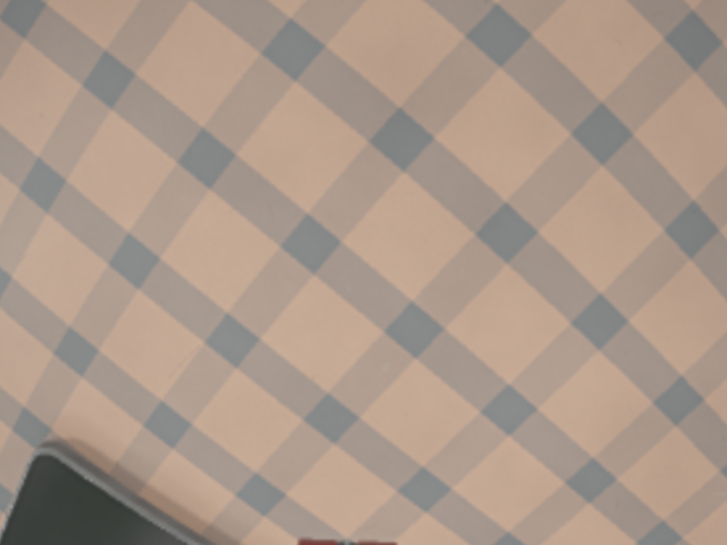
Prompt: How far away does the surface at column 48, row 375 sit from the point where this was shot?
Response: Roughly 9.2 inches

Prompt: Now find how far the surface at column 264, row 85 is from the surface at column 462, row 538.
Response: Roughly 6.8 inches

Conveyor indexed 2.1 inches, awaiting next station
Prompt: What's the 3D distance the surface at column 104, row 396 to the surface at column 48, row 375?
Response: Roughly 0.9 inches

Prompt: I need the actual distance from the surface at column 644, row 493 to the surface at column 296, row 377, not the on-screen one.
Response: Roughly 5.2 inches

